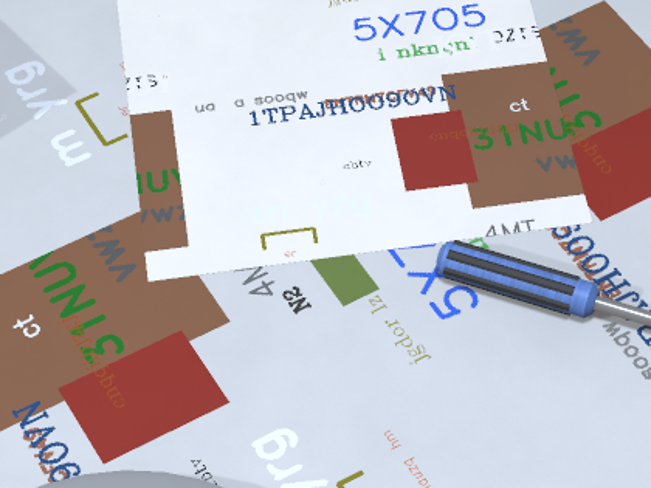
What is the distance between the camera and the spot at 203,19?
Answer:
1.116 m
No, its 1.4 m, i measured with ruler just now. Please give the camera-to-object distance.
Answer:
1.4 m
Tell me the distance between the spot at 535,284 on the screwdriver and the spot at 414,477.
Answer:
0.136 m
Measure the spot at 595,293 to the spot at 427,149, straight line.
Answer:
0.157 m
